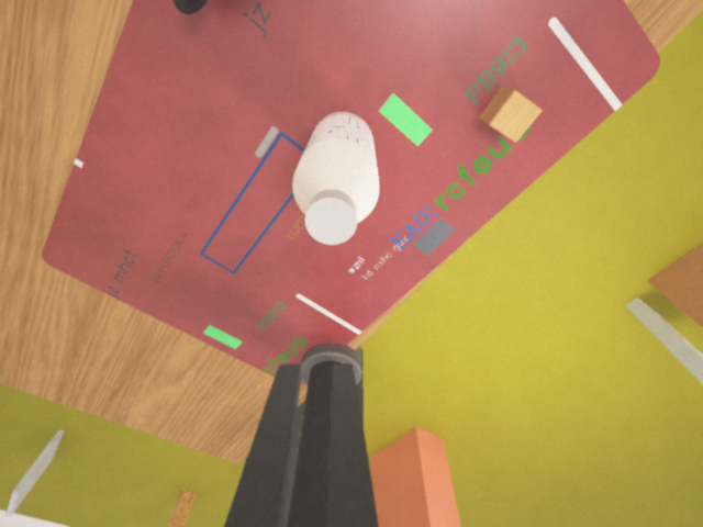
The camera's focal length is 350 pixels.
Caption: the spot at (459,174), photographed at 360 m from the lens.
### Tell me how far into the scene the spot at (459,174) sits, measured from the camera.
Roughly 355 mm. The 360 m figure must have the wrong number or unit.

